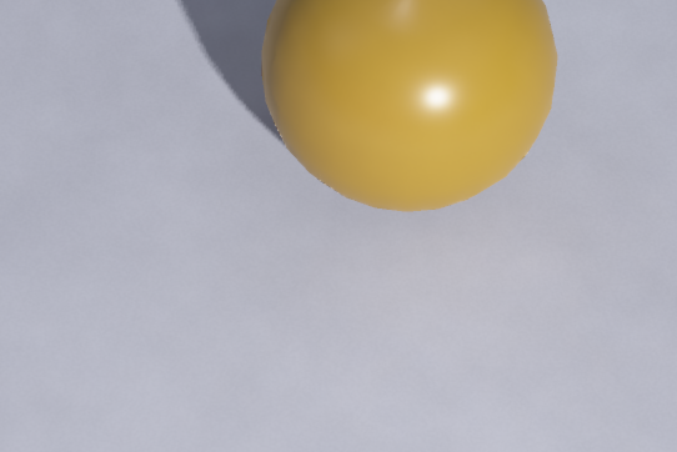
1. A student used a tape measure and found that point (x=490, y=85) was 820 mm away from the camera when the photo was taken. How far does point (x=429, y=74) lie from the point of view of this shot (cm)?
81.4
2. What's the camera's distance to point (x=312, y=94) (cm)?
82.5
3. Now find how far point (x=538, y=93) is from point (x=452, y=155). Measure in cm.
3.1
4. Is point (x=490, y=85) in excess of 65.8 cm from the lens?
yep
